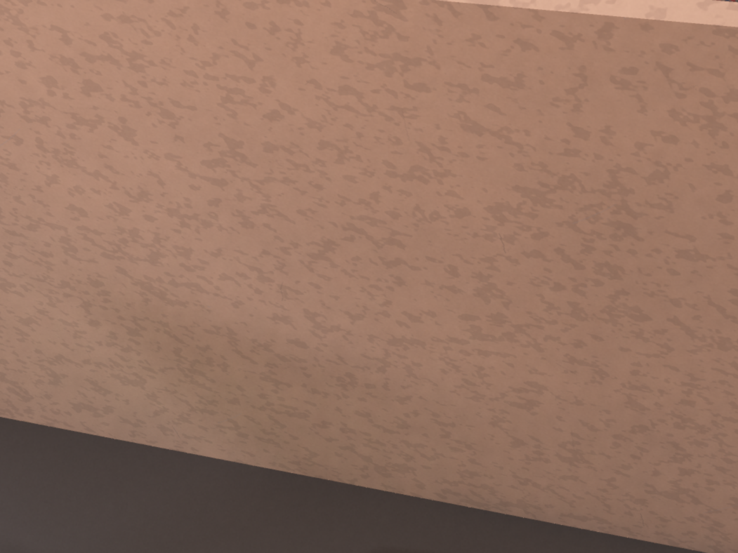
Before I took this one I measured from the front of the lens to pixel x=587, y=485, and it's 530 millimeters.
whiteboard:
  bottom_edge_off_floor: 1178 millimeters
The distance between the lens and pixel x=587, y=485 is 530 millimeters.
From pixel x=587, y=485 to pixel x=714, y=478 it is 38 millimeters.
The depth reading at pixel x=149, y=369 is 557 millimeters.
